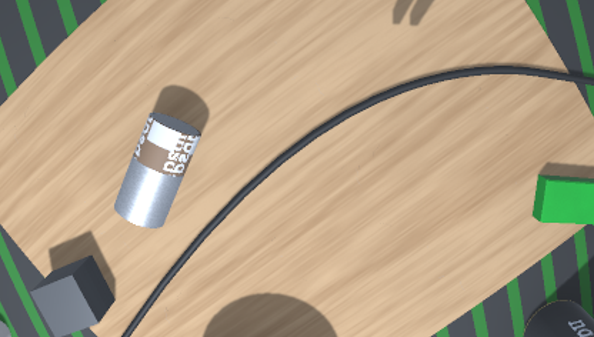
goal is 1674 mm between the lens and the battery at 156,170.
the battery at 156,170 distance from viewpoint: 302 mm
